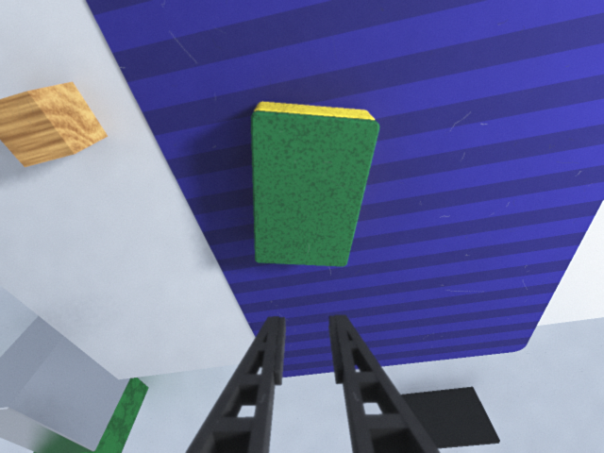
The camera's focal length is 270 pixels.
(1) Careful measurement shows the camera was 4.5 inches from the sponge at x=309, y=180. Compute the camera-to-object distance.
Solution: Depth: 4.5 inches.
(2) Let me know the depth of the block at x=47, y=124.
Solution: It's 3.9 inches away.
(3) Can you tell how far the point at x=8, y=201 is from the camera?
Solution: It's 5.6 inches away.
